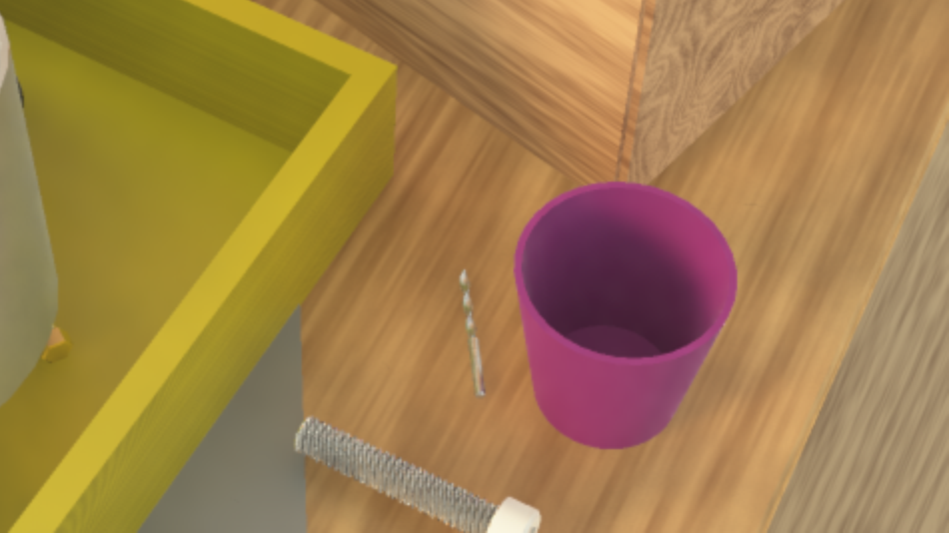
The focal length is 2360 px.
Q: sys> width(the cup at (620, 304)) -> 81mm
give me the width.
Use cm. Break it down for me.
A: Real span = 8.1 cm (as stated)
No estimate is needed, so the answer is 8.1 cm.
